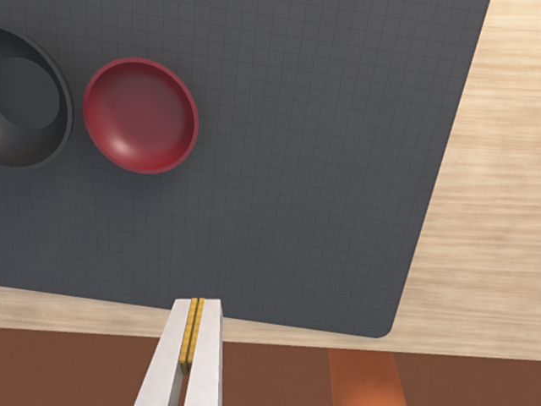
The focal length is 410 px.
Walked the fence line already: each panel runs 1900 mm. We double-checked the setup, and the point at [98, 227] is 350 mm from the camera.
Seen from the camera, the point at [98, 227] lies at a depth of 350 mm.
